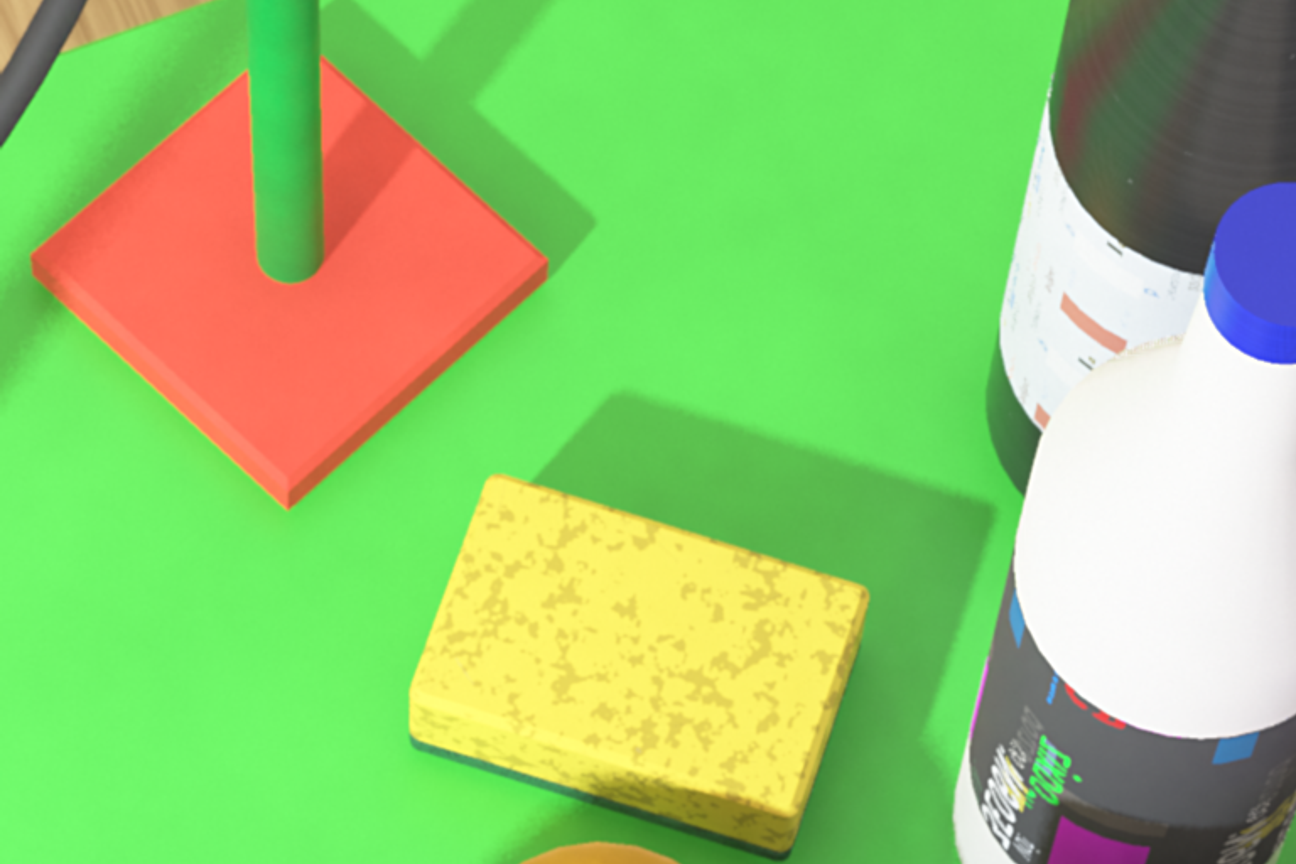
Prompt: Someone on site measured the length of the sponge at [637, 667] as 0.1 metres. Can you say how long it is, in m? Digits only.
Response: 0.1

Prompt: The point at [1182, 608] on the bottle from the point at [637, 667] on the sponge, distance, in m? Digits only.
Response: 0.22

